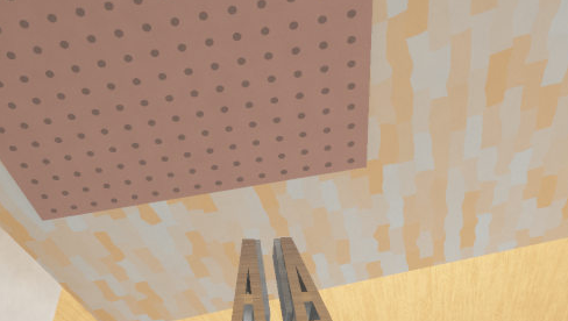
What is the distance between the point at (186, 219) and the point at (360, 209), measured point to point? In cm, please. Roughly 24.1 cm.
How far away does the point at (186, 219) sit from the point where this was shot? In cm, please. Roughly 56.9 cm.
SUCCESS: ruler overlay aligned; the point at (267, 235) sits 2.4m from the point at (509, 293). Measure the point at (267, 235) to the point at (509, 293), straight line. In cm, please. 240 cm.
